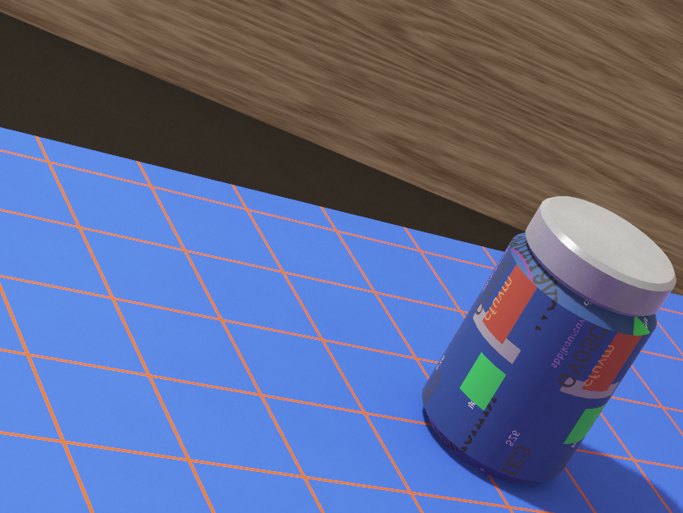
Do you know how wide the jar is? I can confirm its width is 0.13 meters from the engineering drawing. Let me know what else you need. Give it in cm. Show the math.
Real size = 13.0 cm (from the question)
No estimate is needed, so the answer is 13.0 cm.
